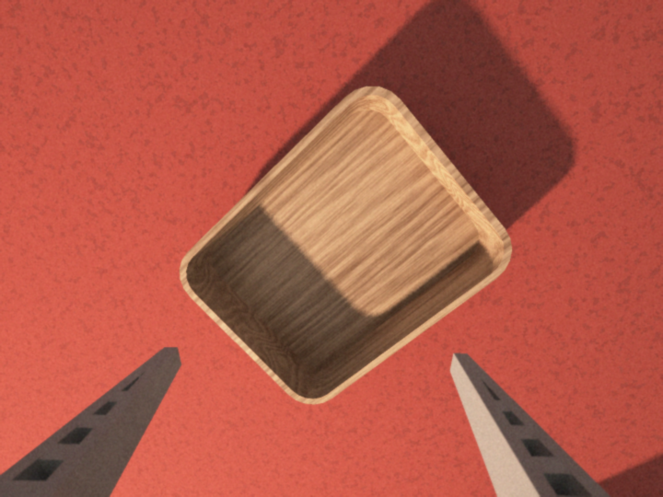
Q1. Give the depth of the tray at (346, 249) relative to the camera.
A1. About 22.4 cm.

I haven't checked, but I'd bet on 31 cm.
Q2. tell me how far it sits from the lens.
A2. About 22.4 cm.

